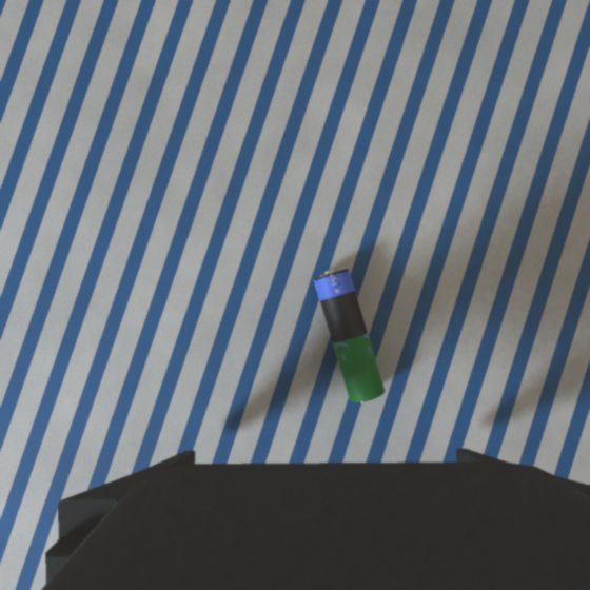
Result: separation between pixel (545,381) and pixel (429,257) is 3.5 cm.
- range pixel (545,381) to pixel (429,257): 3.5 cm.
